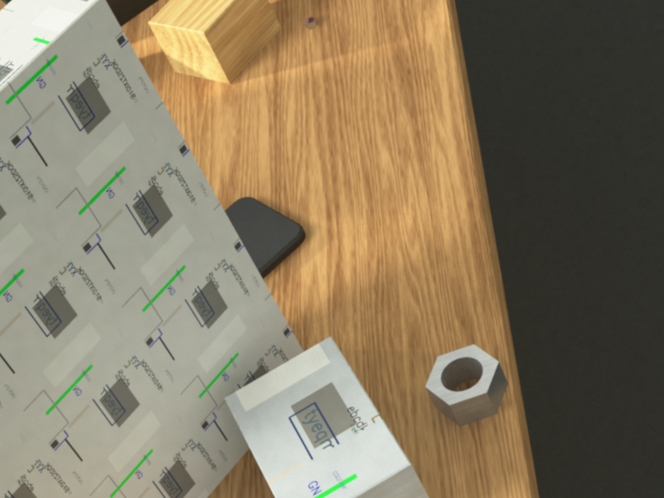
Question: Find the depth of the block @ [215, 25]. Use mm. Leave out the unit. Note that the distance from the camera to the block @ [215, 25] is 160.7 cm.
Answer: 1607

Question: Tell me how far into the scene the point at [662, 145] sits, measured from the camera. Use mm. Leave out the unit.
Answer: 2692

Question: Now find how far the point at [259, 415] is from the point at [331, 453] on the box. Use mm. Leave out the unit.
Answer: 79

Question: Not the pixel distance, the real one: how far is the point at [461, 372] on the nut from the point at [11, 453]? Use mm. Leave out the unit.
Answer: 364

